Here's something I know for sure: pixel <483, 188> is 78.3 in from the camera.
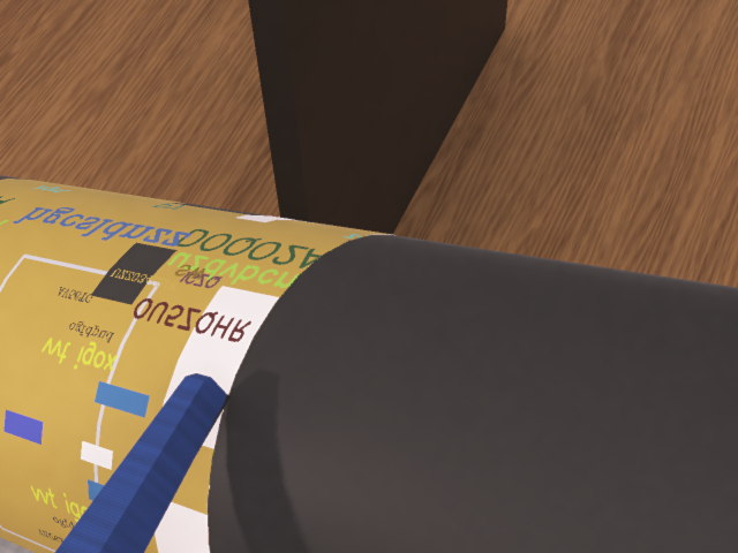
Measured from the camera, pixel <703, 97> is 82.4 in away.
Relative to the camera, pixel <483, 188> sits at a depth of 78.3 in.
